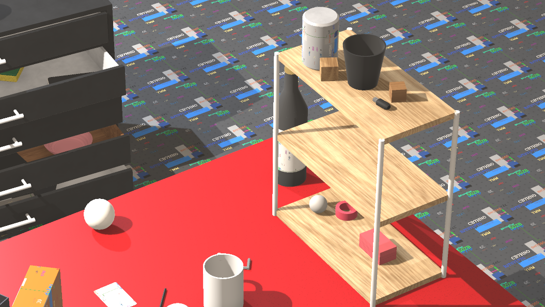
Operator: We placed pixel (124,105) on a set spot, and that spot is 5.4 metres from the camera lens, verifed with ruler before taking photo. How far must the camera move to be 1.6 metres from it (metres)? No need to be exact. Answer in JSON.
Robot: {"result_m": 3.8}
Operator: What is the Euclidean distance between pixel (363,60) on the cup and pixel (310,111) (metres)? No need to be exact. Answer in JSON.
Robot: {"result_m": 1.8}
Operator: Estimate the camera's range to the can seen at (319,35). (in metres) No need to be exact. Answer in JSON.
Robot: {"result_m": 3.6}
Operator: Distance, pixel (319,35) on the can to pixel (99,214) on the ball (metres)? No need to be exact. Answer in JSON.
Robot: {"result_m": 0.6}
